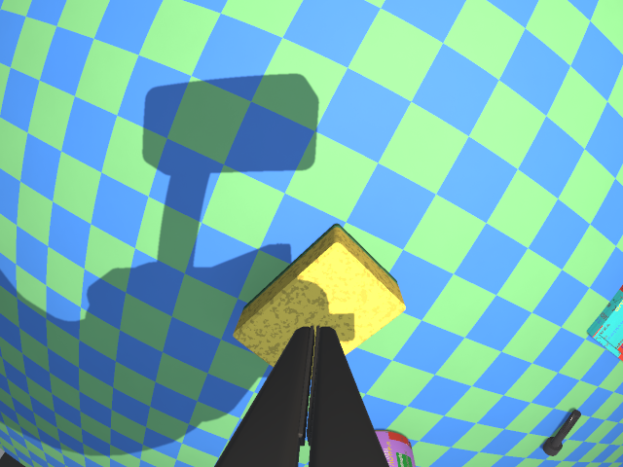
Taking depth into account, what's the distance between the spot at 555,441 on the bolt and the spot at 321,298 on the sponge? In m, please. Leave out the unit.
0.344
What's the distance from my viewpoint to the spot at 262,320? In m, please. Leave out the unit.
0.211
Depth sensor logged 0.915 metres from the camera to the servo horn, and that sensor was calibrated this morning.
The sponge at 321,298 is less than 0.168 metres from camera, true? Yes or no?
No.
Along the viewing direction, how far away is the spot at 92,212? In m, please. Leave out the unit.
0.231
